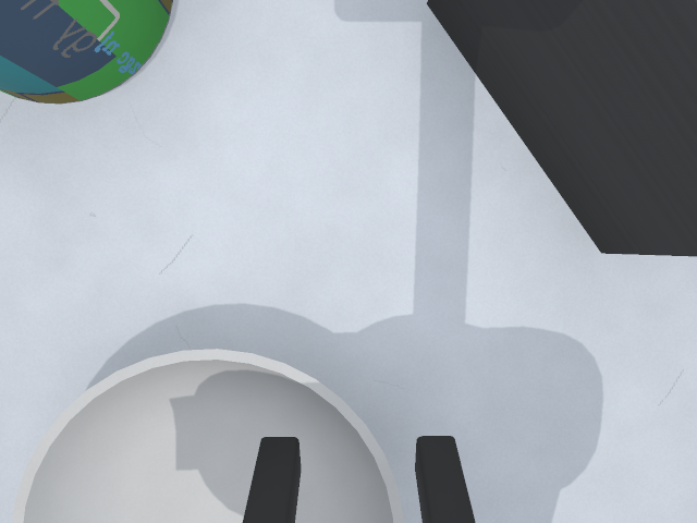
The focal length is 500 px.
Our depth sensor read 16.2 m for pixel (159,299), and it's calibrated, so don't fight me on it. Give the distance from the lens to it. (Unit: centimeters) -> It looks closer to 16.2 centimeters, so I'd double-check that 16.2 m.
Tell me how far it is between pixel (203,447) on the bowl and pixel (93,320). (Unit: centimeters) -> about 5.4 centimeters
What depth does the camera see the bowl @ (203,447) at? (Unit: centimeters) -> about 16 centimeters
